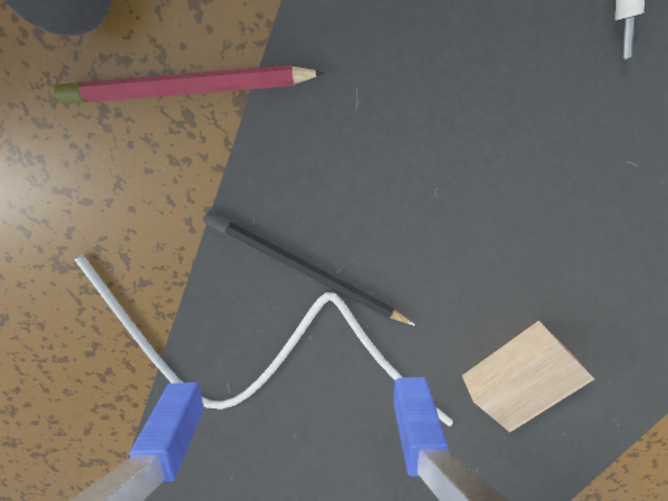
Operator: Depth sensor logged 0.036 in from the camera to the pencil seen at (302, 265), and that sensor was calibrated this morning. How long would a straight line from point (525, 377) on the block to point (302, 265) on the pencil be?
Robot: About 6.2 in, straight-line.
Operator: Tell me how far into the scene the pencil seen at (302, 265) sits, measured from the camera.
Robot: Roughly 8.7 in. The 0.036 in figure must have the wrong number or unit.
